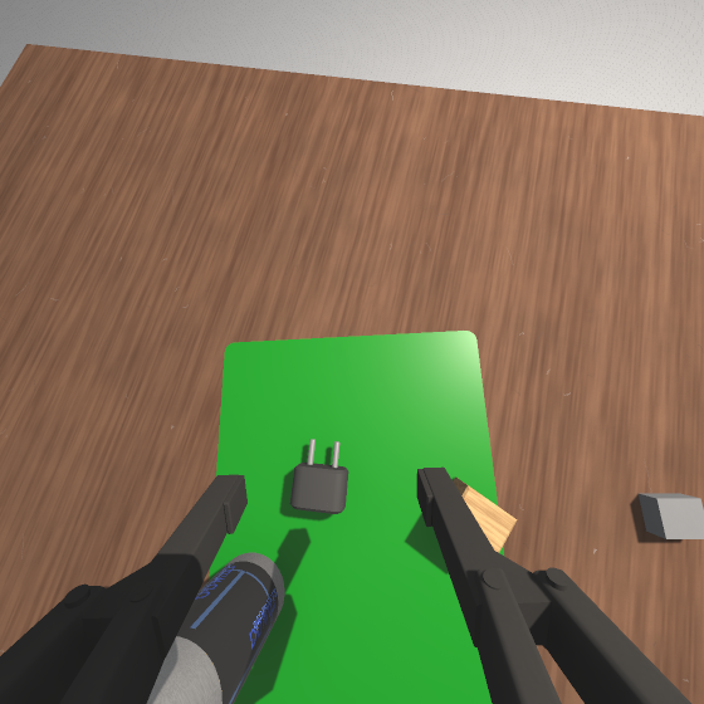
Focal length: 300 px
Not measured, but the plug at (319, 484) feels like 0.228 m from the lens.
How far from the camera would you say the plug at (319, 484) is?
0.214 m.
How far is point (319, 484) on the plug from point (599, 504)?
0.202 m.
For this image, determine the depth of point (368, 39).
1.301 m.
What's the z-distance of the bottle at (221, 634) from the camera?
0.151 m.
